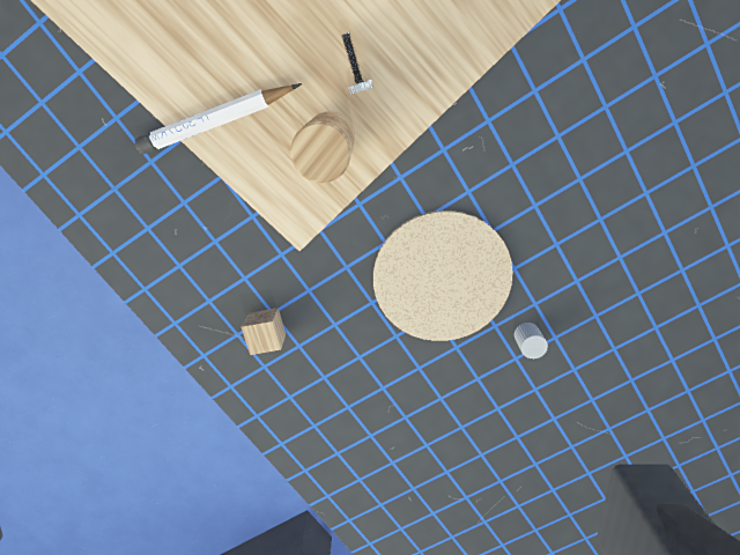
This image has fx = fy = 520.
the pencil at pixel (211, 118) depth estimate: 31.2 centimetres
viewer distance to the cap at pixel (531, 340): 35.6 centimetres
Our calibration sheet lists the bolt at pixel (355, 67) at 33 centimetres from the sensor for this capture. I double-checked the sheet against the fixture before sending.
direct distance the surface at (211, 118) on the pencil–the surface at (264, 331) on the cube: 15.2 centimetres
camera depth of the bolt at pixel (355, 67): 33 centimetres
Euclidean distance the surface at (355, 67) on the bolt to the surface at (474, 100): 8.1 centimetres
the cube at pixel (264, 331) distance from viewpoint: 38.5 centimetres
